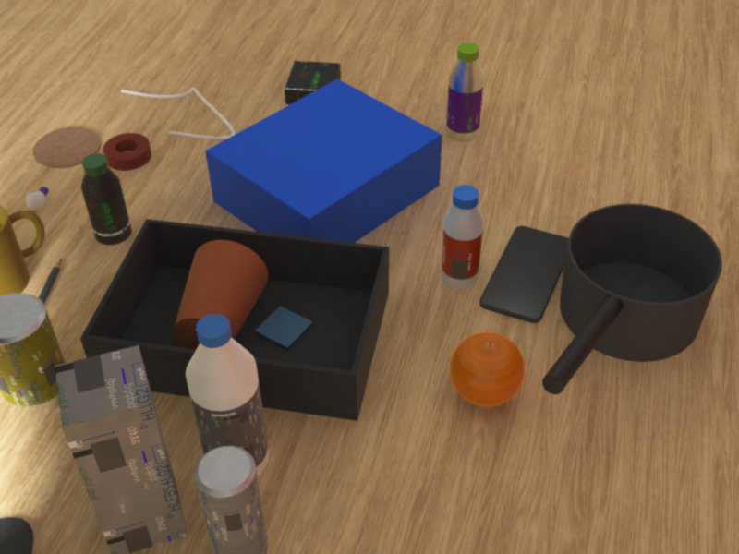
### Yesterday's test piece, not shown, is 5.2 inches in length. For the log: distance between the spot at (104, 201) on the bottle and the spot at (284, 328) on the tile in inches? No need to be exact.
In the real scene, the spot at (104, 201) on the bottle and the spot at (284, 328) on the tile are separated by 11 inches, point to point.

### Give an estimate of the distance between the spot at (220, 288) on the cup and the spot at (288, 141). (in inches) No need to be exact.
As the crow flies, the spot at (220, 288) on the cup to the spot at (288, 141) is 11 inches.

